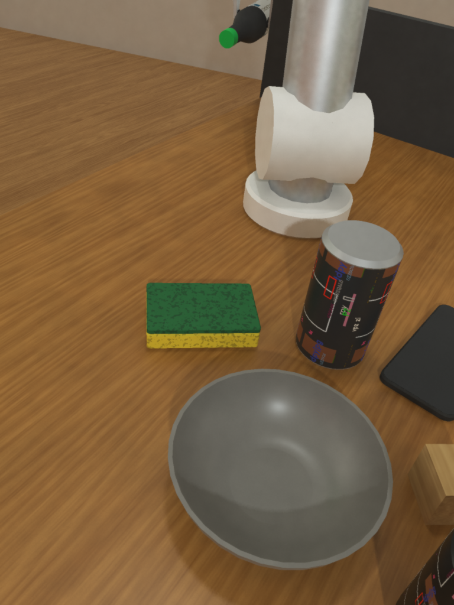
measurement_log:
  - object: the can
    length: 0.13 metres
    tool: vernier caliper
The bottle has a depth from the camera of 0.947 metres.
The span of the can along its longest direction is 0.13 metres.
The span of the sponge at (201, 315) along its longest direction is 0.1 metres.
